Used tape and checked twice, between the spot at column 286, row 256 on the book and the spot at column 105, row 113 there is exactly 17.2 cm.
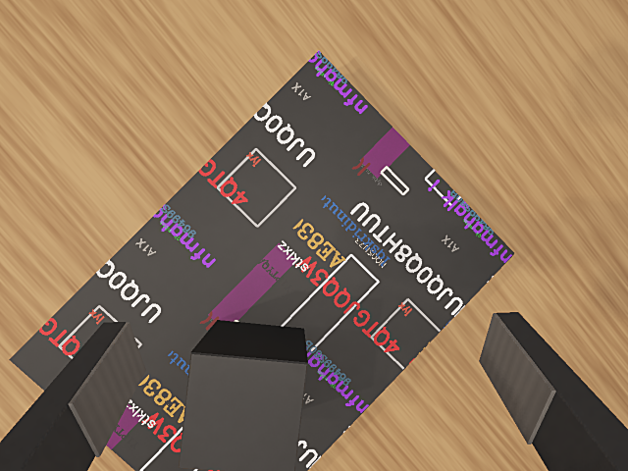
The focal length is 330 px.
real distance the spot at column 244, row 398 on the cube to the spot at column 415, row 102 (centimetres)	23.6
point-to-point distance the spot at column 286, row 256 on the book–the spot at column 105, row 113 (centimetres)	17.2
